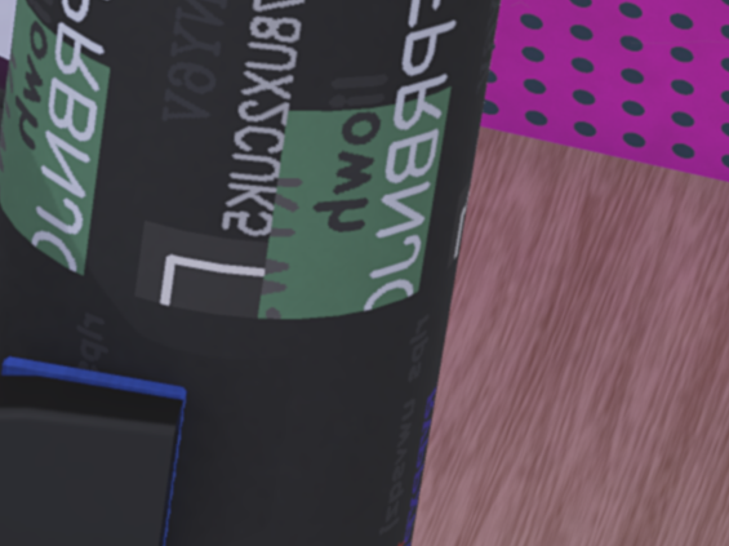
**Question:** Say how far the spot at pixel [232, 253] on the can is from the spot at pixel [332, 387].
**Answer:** 0.9 in

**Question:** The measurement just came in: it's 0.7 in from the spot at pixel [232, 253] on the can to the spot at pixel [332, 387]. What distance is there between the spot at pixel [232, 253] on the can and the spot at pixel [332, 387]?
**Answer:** 0.7 in

